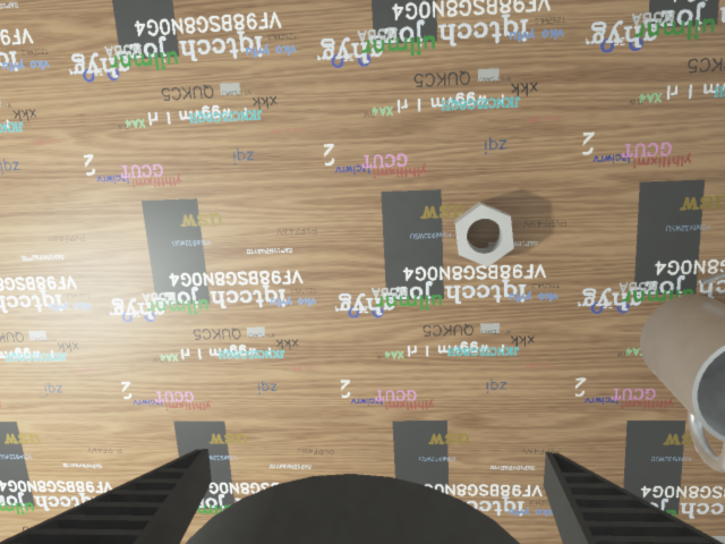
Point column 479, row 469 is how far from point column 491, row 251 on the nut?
roughly 0.185 m
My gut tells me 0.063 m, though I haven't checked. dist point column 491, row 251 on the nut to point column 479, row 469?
roughly 0.185 m
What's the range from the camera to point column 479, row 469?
About 0.444 m.
